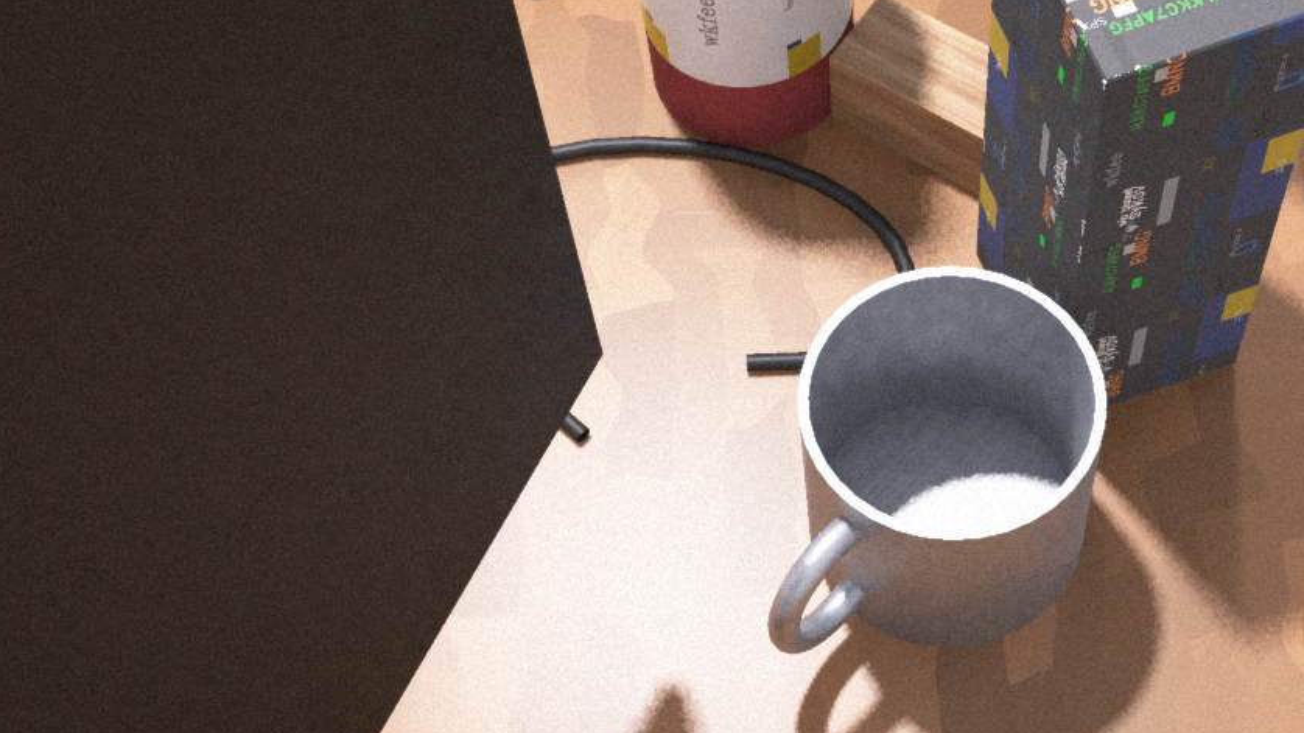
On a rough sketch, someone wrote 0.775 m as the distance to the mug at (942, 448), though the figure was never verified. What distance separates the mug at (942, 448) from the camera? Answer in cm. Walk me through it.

Real size ≈ 12.5 cm
Opposite edges: (919, 643), (970, 268)
Size in the image = √((970 - 919)² + (643 - 268)²) = 378 px
Focal length ≈ 2250 px
Distance = focal length × real size / size in the image = 2250 × 12.5 / 378 = 74.4 cm
